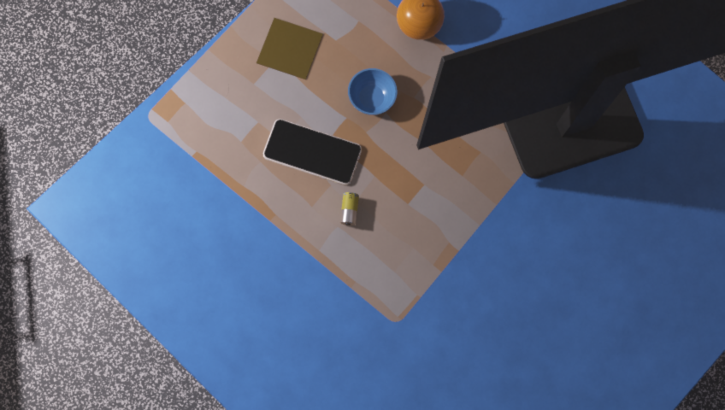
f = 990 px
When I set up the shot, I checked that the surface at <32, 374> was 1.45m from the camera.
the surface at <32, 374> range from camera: 1.45m
